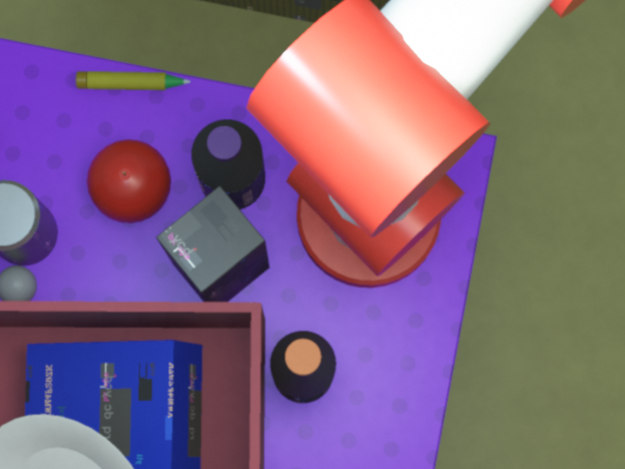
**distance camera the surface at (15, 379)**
about 5.3 feet

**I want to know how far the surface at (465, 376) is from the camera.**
about 7.8 feet

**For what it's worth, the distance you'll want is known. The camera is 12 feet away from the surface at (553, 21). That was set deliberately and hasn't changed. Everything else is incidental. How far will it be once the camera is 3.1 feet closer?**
8.9 feet

